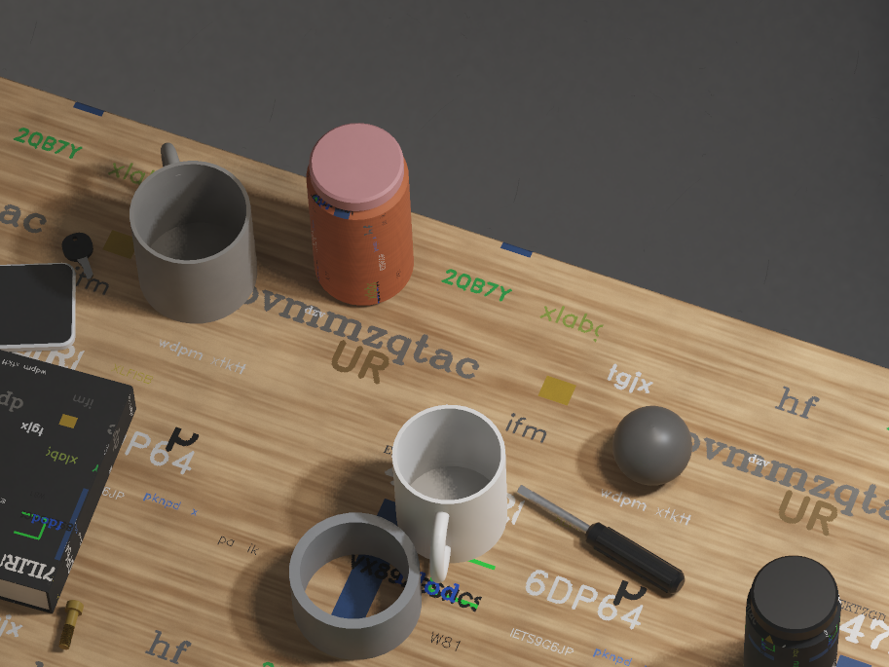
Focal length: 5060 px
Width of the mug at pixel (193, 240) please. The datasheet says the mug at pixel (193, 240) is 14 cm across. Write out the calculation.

Actual size ~ 14.0 cm (your figure)
There's nothing to calculate: the width is 14.0 cm.
